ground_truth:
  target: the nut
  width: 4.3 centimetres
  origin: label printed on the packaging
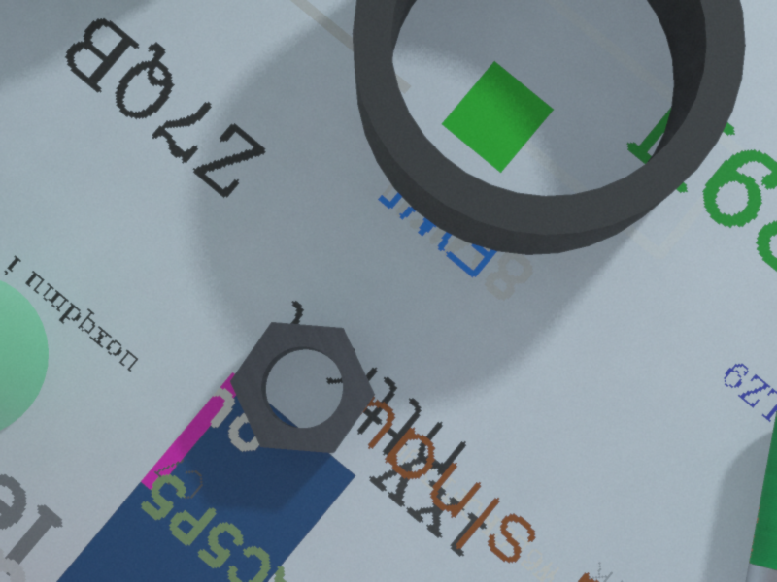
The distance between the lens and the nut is 58.9 centimetres.
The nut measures 4.3 centimetres across.
